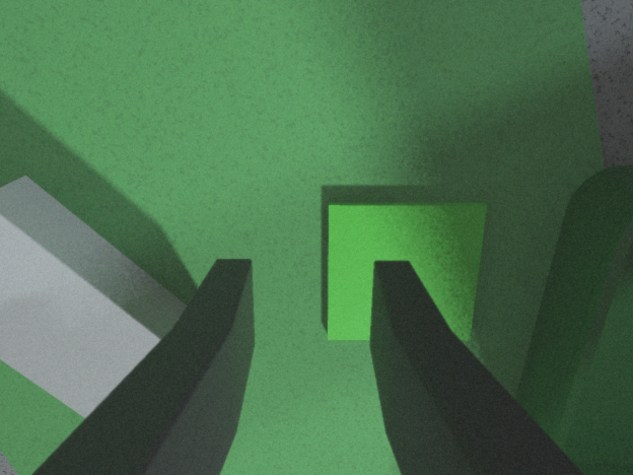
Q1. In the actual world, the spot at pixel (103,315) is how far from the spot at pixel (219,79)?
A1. 8.6 centimetres

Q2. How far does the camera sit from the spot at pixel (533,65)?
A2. 16.4 centimetres

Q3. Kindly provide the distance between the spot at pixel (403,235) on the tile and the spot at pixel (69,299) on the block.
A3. 11.4 centimetres

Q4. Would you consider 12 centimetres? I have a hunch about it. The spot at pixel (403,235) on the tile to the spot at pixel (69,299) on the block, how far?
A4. 11.4 centimetres

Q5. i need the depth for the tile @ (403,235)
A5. 18.3 centimetres

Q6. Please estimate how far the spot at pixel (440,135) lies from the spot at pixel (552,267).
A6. 6.6 centimetres

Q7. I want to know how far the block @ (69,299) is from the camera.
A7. 16.8 centimetres

